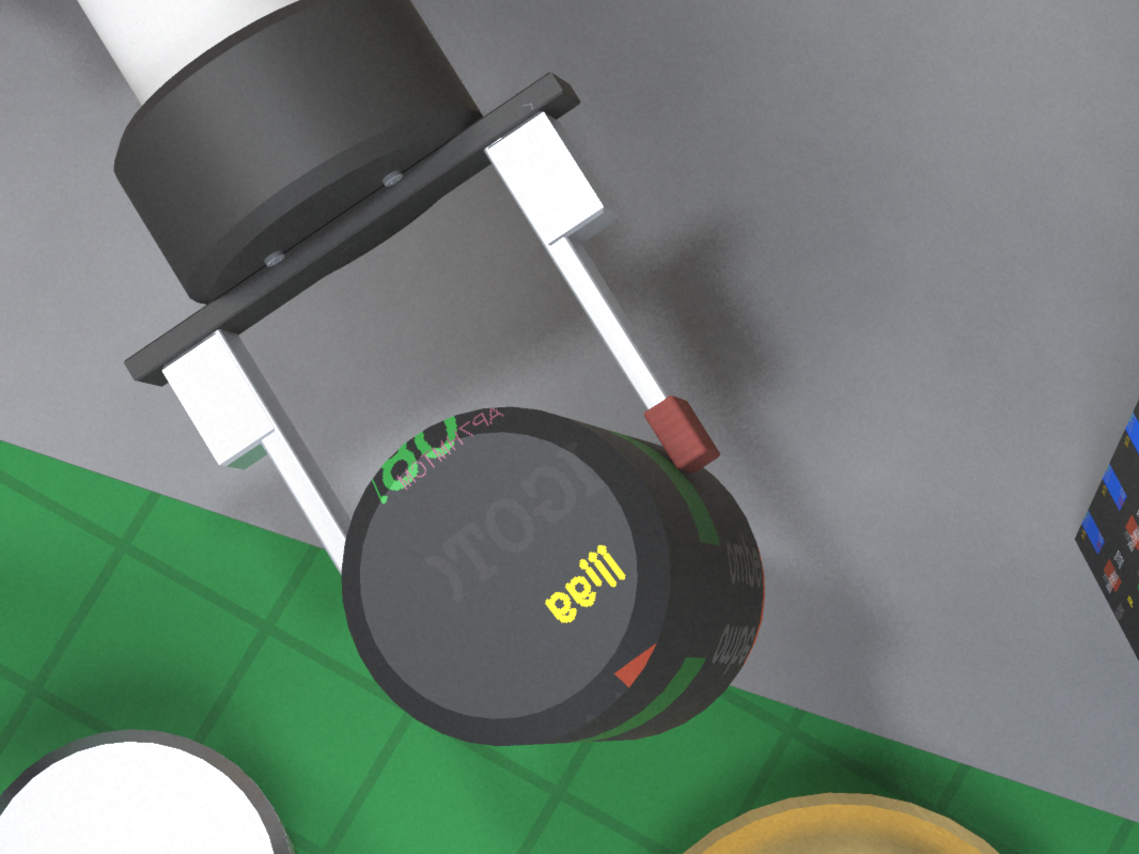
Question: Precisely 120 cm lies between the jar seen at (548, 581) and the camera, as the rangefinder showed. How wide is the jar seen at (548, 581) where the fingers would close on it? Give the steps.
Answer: Depth = 120.0 cm (given)
Edge pixels: (545, 411), (560, 743)
Apparent span = sqrt((560 - 545)**2 + (743 - 411)**2) = 332 px
Focal length ~ 4050 px
Physical span = depth * apparent span / focal length = 120.0 * 332 / 4050 = 9.8 cm
